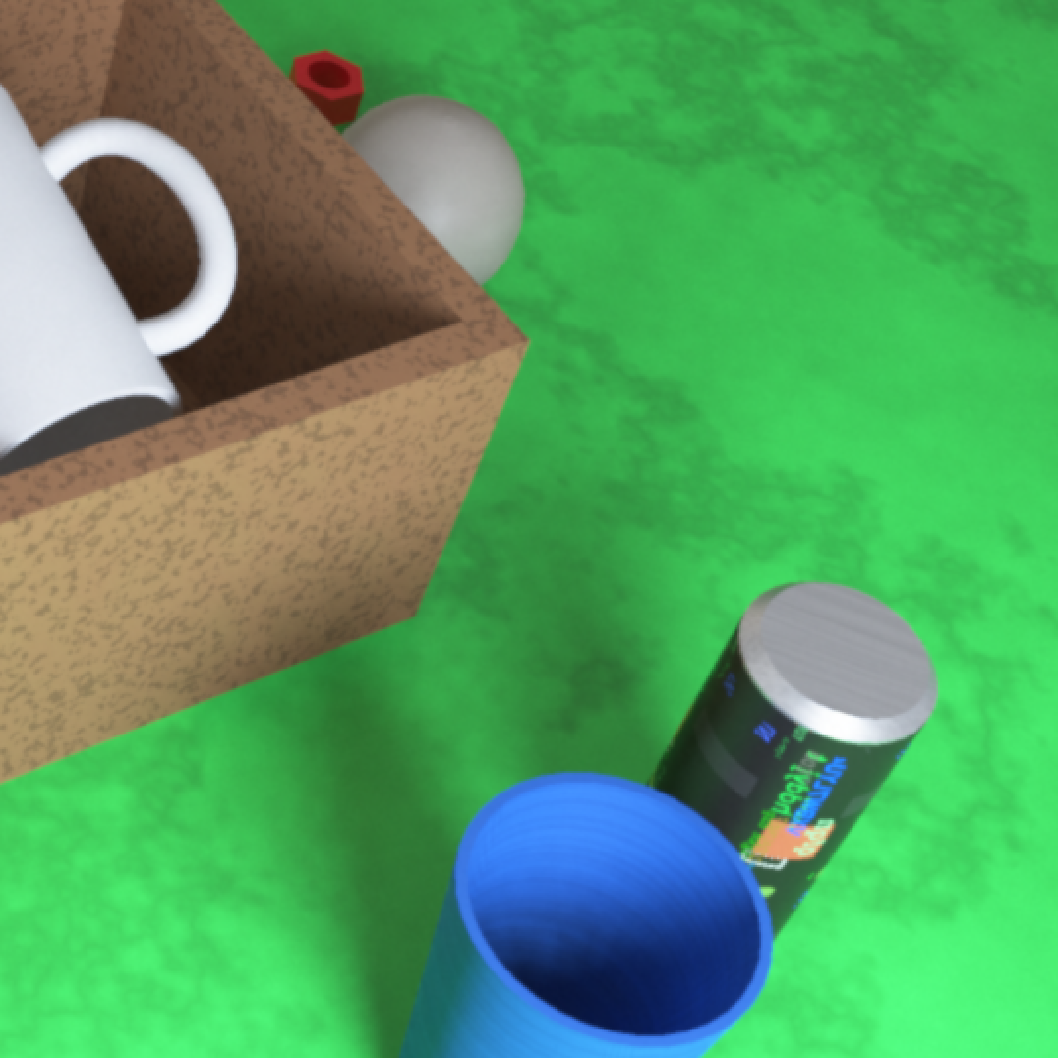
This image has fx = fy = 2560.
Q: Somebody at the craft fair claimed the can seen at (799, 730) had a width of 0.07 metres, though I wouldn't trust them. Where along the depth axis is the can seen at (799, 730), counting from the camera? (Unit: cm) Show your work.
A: Real size ≈ 5.2 cm
Endpoints: (702, 684), (870, 801)
Size in the image = √((870 − 702)² + (801 − 684)²) = 205 px
Depth = focal length × real size / size in the image = 2560 × 5.2 / 205 = 64.9 cm
